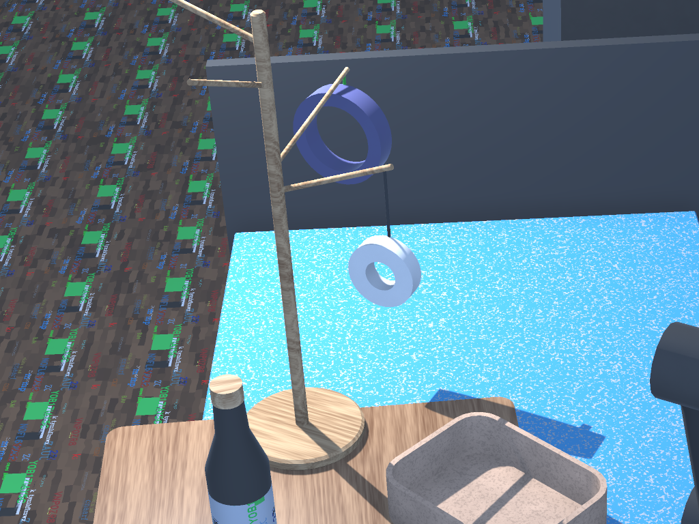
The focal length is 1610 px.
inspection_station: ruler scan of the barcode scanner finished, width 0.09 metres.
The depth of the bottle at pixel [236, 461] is 1.46 metres.
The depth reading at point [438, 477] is 1.67 metres.
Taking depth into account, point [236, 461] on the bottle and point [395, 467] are 0.22 metres apart.
